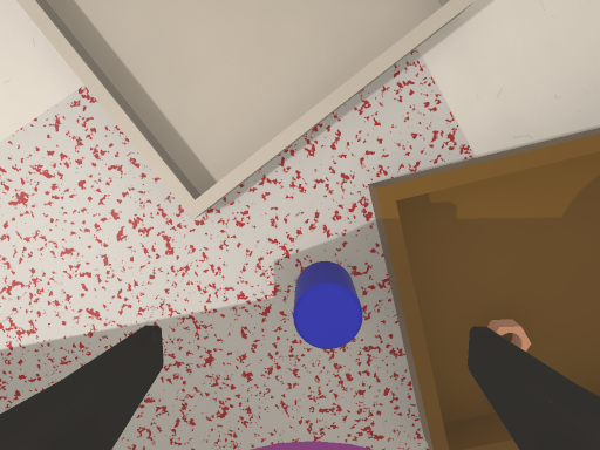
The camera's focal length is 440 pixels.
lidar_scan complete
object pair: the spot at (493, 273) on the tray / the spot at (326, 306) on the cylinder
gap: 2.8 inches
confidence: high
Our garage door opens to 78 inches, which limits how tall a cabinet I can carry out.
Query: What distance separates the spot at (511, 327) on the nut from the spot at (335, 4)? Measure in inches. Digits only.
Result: 5.2
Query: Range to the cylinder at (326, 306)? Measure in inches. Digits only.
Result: 5.5
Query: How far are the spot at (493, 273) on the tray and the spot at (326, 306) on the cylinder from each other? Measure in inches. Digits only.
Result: 2.8
